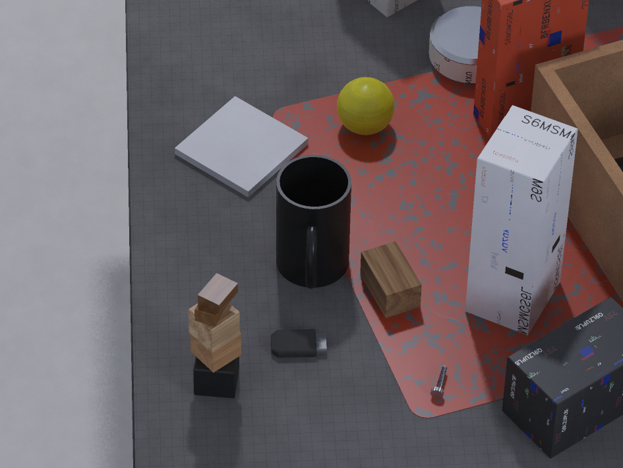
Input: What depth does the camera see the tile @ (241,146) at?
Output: About 274 centimeters.
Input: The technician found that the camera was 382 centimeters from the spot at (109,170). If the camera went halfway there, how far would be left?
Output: That would be 191 centimeters.
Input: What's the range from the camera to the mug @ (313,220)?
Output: The camera is 256 centimeters from the mug @ (313,220).
